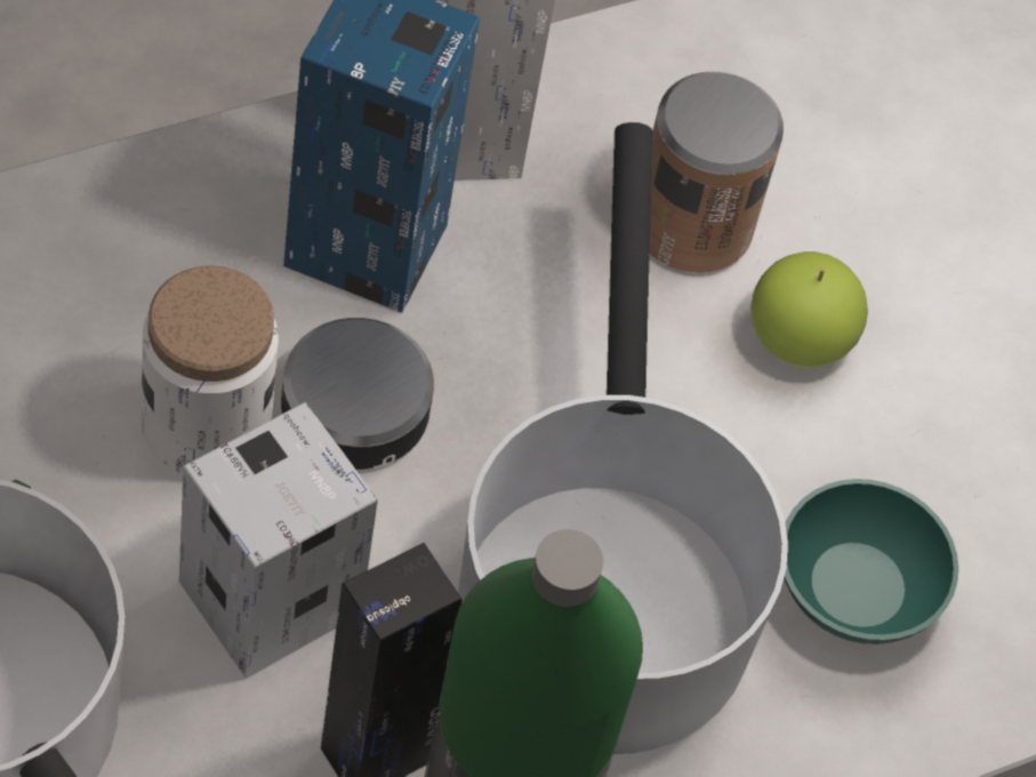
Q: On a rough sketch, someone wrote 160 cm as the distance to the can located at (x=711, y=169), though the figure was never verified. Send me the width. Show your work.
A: Distance from the camera ≈ 173.6 cm
Edges: (652, 159), (766, 187)
Size in pixels = sqrt((766 - 652)^2 + (187 - 159)^2) = 117 px
Focal length ≈ 3000 px
True size = distance from the camera * size in pixels / focal length = 173.6 * 117 / 3000 = 6.8 cm
